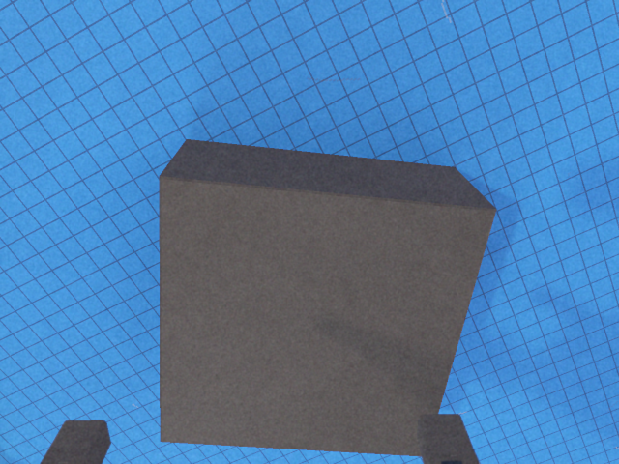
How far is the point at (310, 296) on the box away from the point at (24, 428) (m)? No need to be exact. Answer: 0.22
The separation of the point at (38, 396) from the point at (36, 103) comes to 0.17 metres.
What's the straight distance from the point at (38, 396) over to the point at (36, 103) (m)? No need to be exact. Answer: 0.17
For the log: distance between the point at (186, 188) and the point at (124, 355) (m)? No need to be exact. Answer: 0.14
